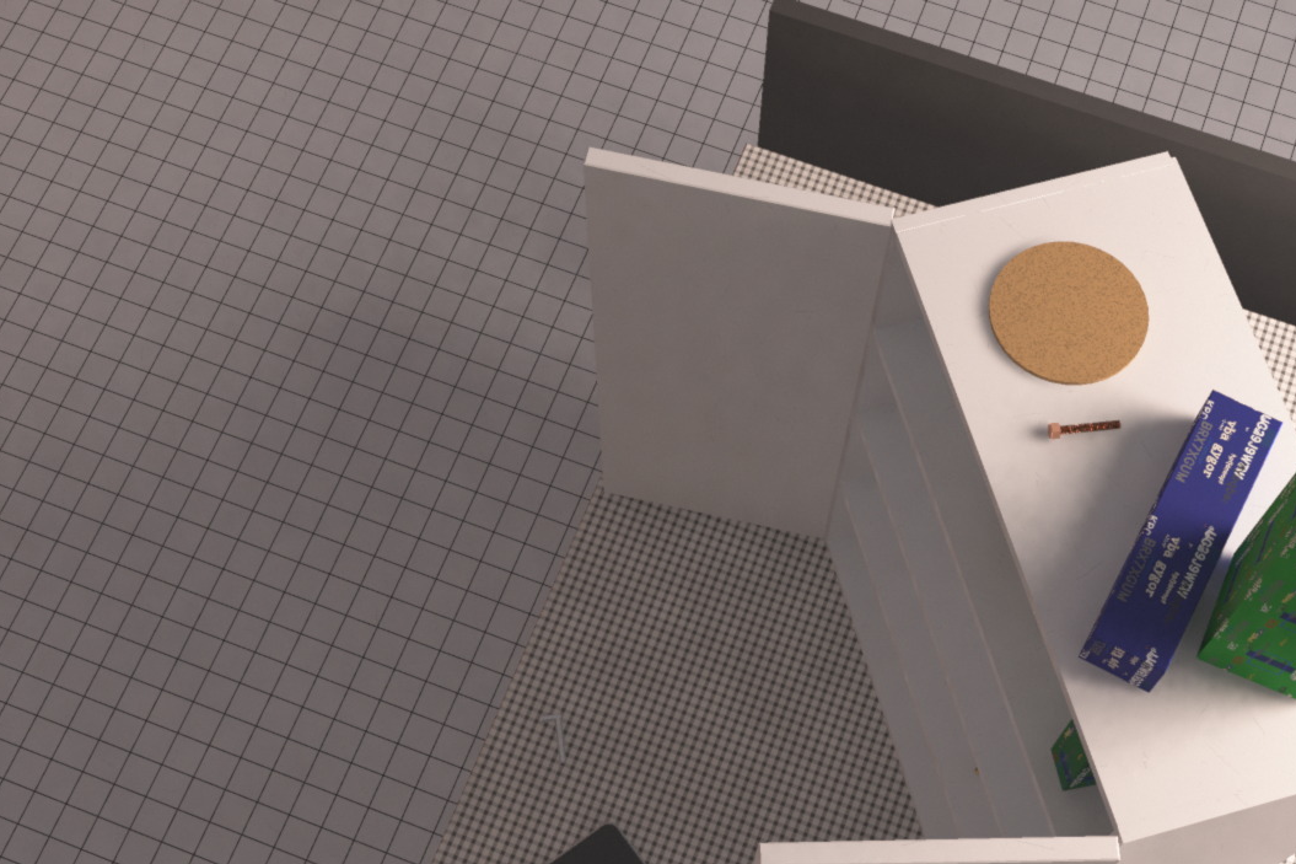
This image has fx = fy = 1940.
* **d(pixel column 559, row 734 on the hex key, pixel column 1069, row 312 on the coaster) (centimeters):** 65.8
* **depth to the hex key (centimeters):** 168.5
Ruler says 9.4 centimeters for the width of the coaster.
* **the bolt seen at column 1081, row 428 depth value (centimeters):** 112
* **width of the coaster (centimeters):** 9.4
